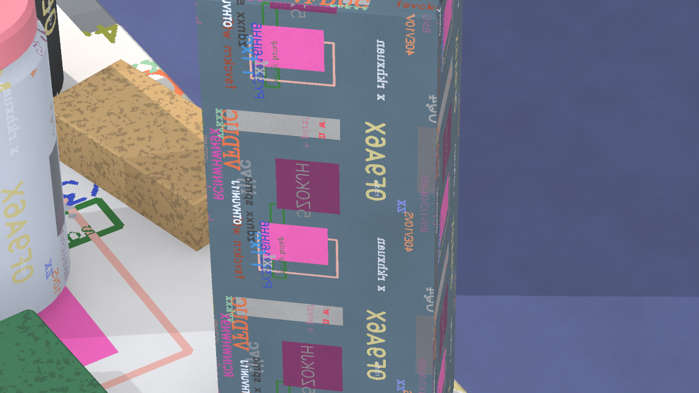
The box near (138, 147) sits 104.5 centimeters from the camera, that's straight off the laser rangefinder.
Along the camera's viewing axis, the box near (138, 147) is 104.5 centimeters out.
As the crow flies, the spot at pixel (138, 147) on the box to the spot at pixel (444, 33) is 27.3 centimeters.
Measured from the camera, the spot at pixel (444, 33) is 80.1 centimeters away.
